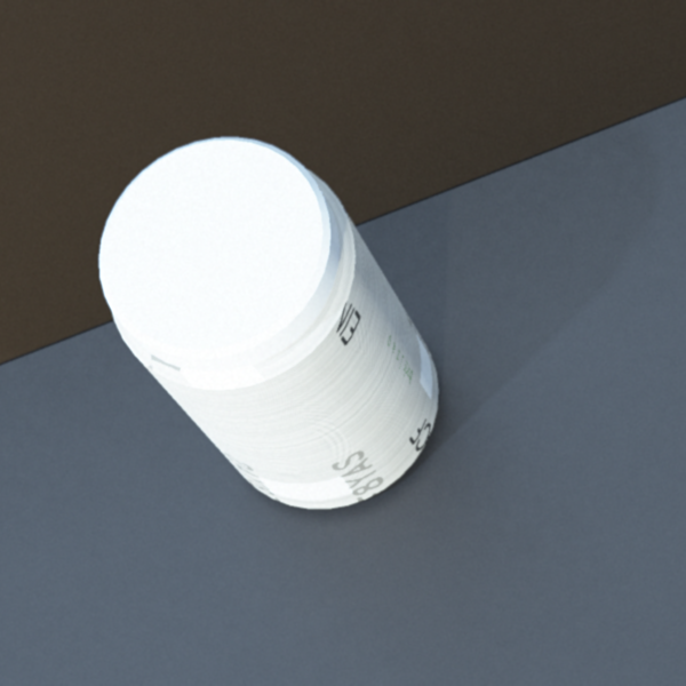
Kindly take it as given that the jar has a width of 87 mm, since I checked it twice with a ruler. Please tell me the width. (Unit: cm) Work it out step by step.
Physical size = 8.7 cm (your figure)
No estimate is needed, so the answer is 8.7 cm.
